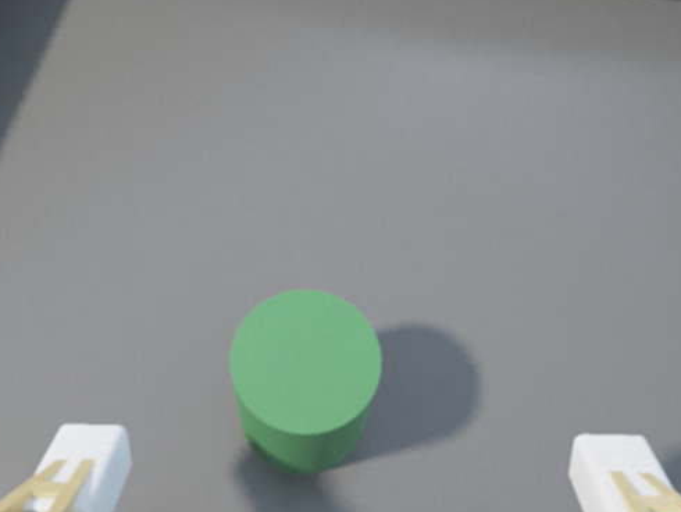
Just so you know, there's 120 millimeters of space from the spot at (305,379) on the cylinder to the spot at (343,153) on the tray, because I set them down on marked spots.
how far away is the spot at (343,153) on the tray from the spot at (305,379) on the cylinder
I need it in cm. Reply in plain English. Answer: Straight line: 12 cm.
